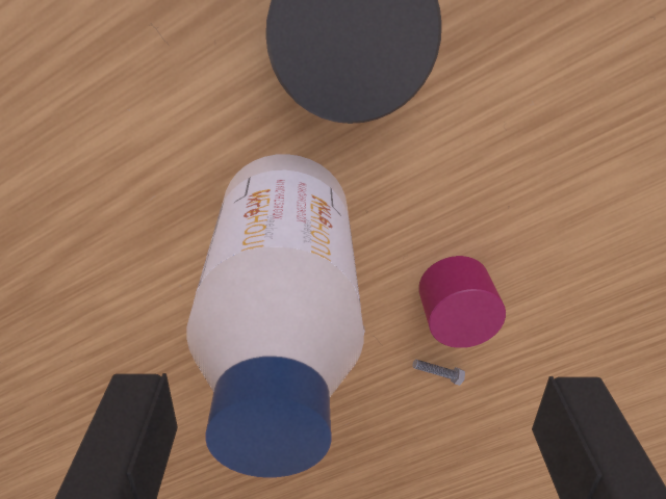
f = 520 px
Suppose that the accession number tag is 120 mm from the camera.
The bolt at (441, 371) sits 267 mm from the camera.
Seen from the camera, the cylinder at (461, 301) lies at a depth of 216 mm.
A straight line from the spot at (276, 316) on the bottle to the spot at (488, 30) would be 126 mm long.
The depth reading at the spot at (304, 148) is 204 mm.
